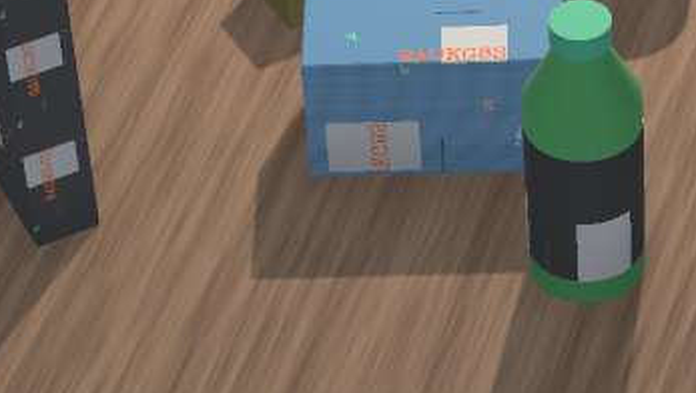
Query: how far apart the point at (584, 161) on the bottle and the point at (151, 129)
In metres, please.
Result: Just about 0.28 m.
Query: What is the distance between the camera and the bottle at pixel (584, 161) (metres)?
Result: Roughly 1.8 m.
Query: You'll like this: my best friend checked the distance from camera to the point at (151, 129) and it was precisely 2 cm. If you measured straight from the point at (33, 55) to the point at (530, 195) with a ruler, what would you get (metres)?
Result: My estimate is 0.25 m.
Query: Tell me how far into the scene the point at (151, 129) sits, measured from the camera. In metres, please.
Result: 2 cm can't be right. It looks like about 1.98 m.
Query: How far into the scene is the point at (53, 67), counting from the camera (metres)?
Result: Around 1.84 m.
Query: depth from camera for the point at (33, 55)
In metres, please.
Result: Looks like 1.83 m.
